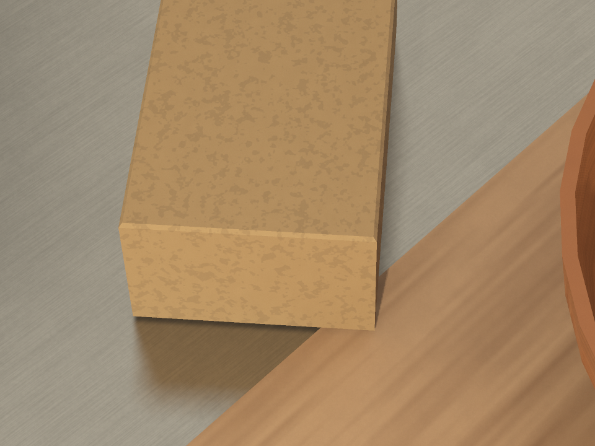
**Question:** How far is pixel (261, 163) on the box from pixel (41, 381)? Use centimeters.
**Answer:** 7.1 centimeters

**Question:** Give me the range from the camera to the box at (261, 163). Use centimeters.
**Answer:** 39.5 centimeters

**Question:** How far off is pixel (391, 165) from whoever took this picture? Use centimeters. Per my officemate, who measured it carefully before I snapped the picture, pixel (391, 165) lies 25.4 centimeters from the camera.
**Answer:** 25.4 centimeters

